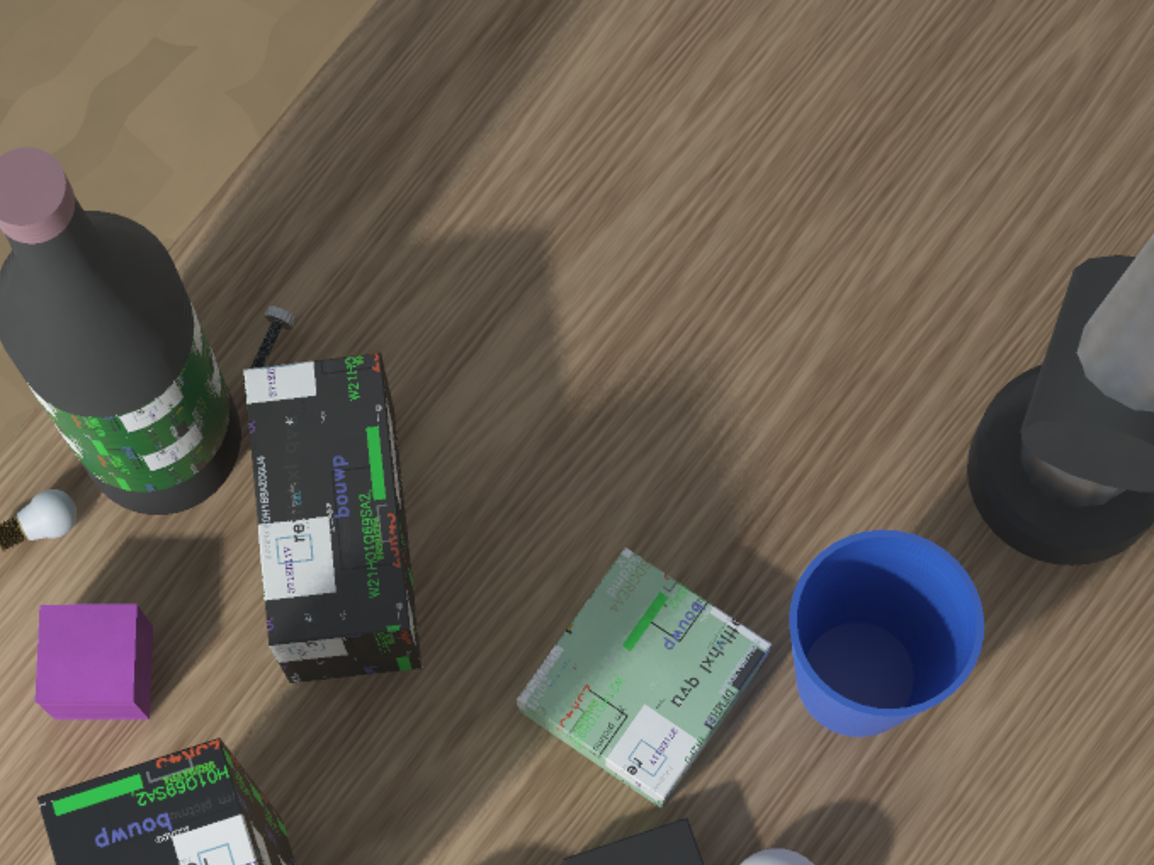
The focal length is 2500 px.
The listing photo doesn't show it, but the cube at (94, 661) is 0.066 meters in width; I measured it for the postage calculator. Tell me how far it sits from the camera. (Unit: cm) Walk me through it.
Actual span = 6.6 cm (as stated)
Edges: (38, 662), (150, 662)
Span in pixels = 150 - 38 = 112 px
Distance from the camera = focal length · actual span / span in pixels = 2500 · 6.6 / 112 = 147.3 cm
